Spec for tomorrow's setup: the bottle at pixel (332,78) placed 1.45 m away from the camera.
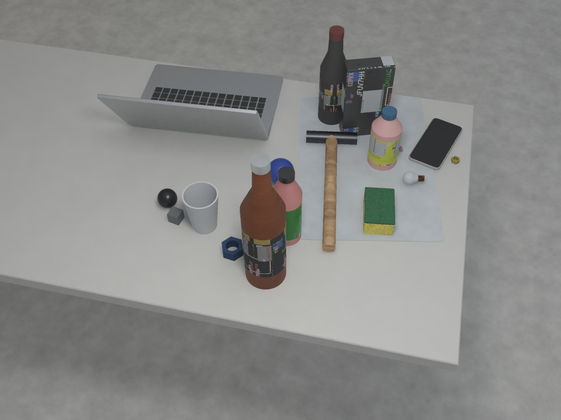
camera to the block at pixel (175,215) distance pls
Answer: roughly 1.27 m
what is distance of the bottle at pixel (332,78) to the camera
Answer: roughly 1.36 m
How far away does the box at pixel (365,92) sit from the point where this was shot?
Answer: roughly 1.35 m
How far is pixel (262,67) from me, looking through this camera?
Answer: roughly 2.59 m
